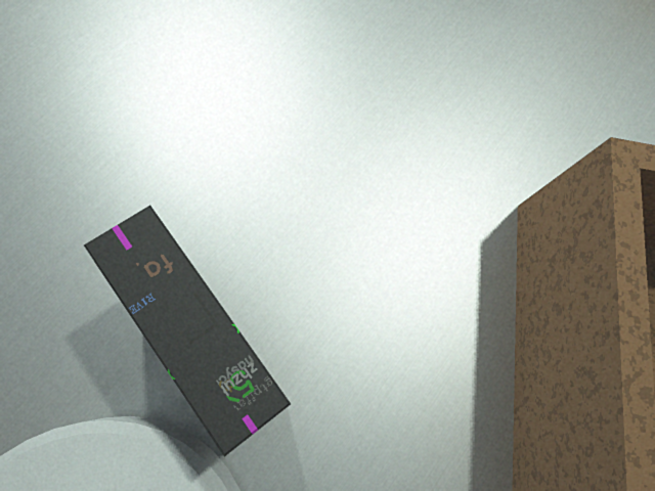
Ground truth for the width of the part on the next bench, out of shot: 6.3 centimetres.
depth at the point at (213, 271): 23.1 centimetres
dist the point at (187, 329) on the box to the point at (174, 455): 5.7 centimetres
